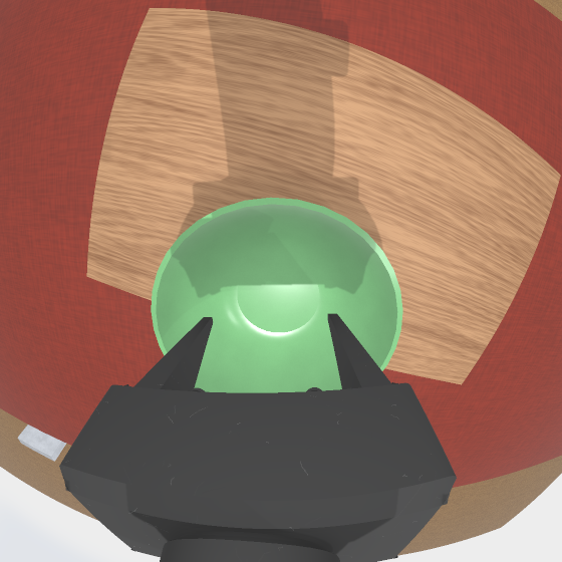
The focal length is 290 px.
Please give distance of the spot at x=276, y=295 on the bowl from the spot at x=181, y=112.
13.3 cm.
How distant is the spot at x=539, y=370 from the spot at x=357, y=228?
29.1 cm.
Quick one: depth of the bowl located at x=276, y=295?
19.1 cm.
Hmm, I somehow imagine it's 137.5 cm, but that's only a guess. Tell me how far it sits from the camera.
19.1 cm.
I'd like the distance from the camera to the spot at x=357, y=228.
12.9 cm.
